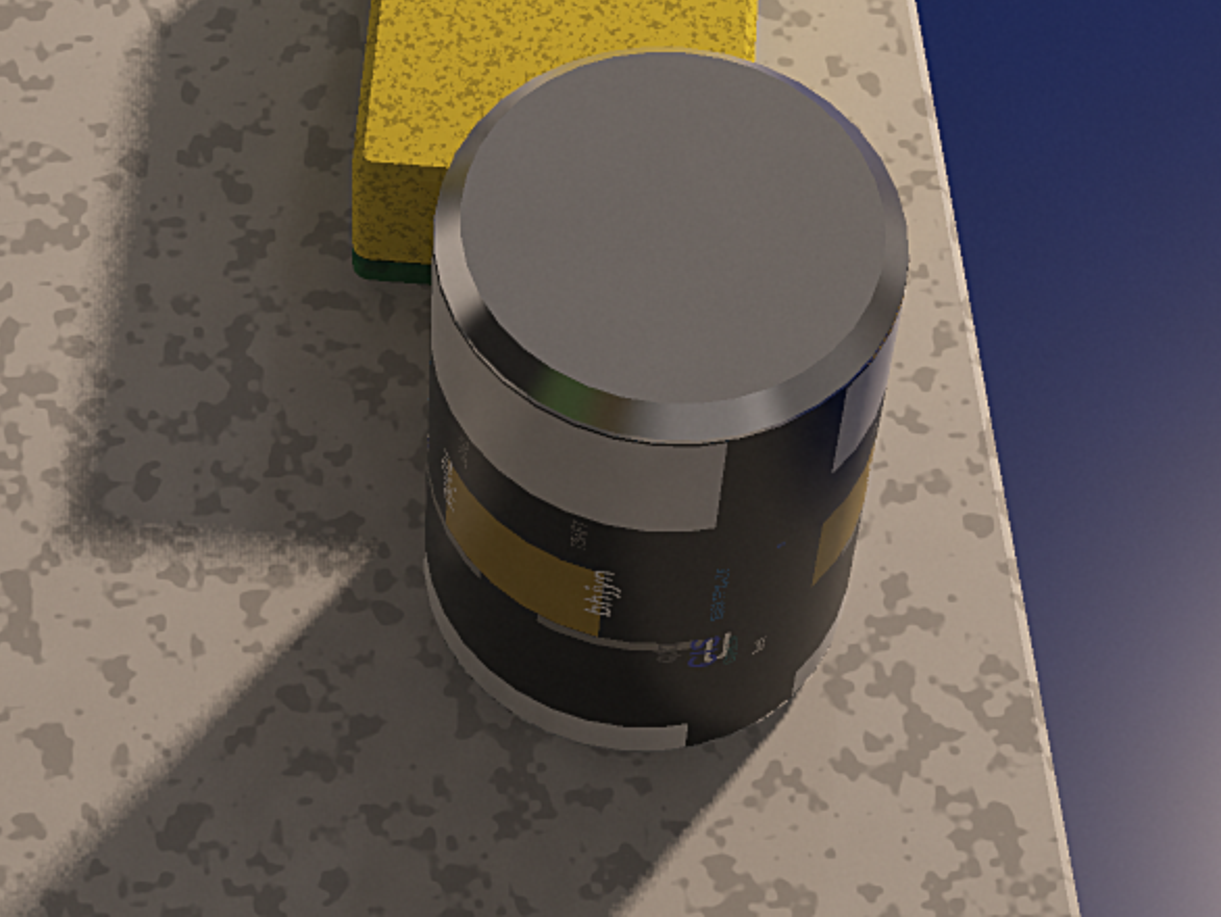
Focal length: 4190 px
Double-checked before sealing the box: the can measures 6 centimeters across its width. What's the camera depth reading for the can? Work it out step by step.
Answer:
True size ≈ 6.0 cm, as given
Edges: (429, 390), (879, 408)
Size in pixels = sqrt((879 - 429)^2 + (408 - 390)^2) = 450 px
Depth = focal length * true size / size in pixels = 4190 * 6.0 / 450 = 55.9 cm
